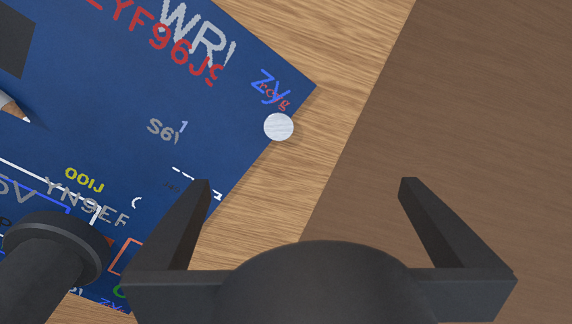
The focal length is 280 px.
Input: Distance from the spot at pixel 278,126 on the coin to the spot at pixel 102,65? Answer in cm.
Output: 13.1cm
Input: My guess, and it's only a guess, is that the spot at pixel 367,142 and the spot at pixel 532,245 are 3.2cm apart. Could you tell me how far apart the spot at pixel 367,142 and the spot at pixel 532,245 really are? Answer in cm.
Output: 119.1cm
